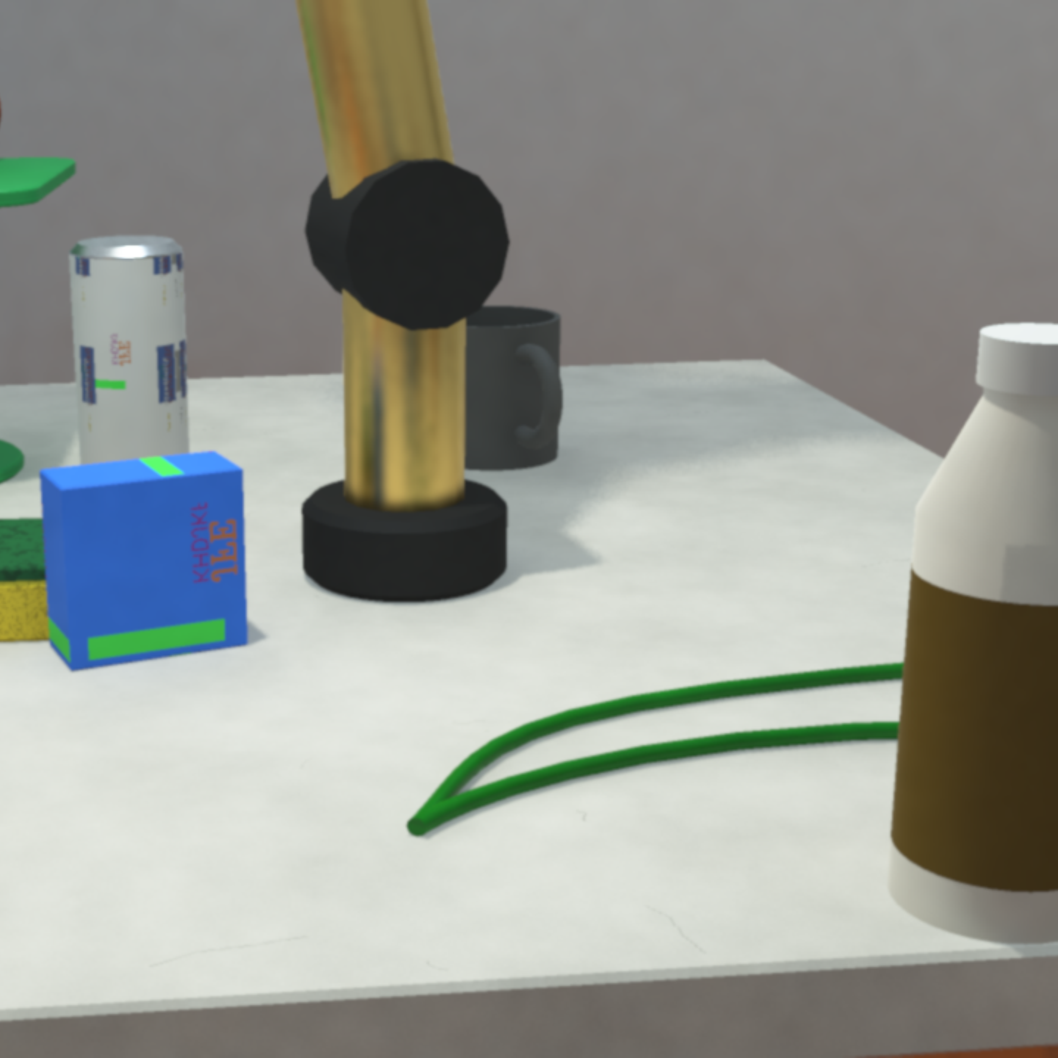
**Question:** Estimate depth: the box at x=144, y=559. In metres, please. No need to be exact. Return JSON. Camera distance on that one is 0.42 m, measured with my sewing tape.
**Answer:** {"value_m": 0.42}

